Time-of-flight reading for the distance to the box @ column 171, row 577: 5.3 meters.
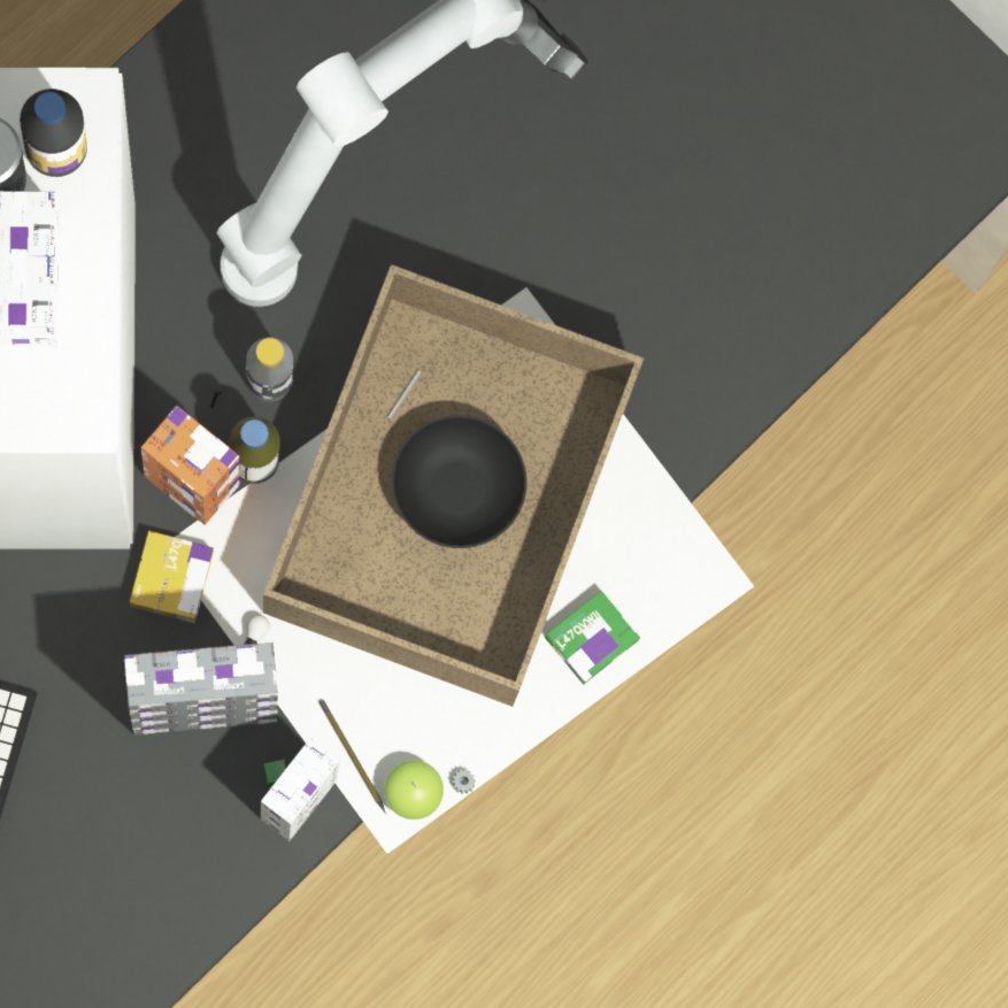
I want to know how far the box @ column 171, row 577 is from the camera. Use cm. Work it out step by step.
Distance from the camera = 530.0 cm (your figure)
There's nothing to calculate: the depth is 530.0 cm.
